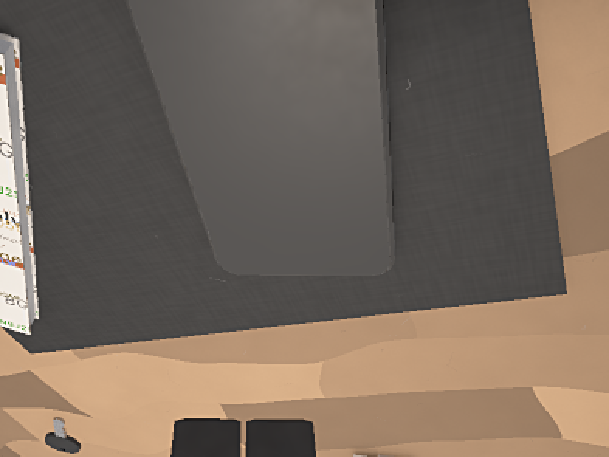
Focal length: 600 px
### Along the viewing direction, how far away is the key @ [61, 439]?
433 mm

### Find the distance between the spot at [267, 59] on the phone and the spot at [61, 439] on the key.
368 mm

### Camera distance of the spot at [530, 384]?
307 mm

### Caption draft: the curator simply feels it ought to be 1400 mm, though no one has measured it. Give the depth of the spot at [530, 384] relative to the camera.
307 mm

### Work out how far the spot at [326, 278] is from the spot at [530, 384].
122 mm

